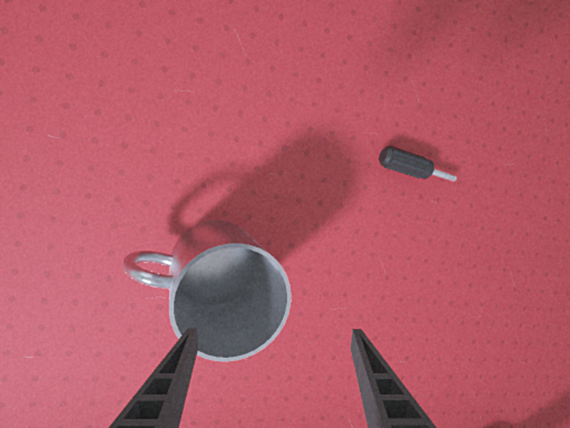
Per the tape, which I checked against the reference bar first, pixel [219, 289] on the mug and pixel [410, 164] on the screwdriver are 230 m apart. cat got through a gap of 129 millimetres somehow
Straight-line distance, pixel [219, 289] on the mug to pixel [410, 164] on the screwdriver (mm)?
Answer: About 234 millimetres, going by the photo. Is 230 m a typo?
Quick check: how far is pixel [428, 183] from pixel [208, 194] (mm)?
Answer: 248 millimetres
